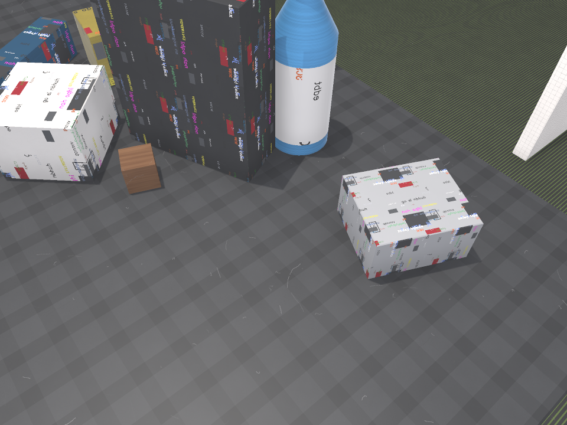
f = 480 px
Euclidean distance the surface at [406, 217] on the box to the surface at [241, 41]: 20.2 cm
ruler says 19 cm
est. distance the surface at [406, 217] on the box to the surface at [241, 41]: 19 cm
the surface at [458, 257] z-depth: 42.2 cm
